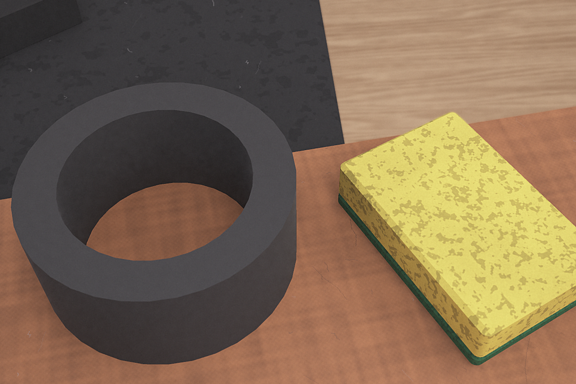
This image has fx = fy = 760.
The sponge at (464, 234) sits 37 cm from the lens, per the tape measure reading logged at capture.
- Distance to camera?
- 37 cm
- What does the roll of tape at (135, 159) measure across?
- 13.1 cm
